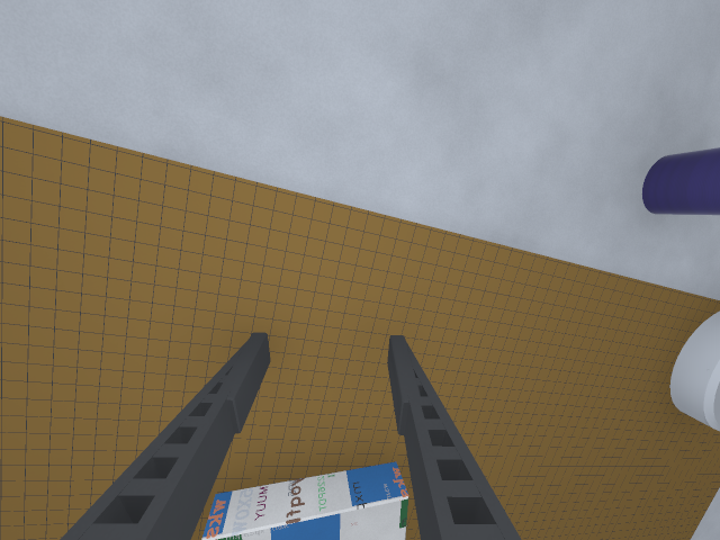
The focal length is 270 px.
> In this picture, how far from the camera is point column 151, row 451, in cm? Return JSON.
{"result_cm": 6.8}
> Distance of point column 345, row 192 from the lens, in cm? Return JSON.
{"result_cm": 11.9}
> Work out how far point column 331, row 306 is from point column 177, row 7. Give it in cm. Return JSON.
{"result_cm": 12.5}
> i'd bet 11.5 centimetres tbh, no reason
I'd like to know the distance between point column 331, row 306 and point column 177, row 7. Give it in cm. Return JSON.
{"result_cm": 12.5}
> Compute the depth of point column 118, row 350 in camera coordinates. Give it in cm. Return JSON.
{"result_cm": 11.1}
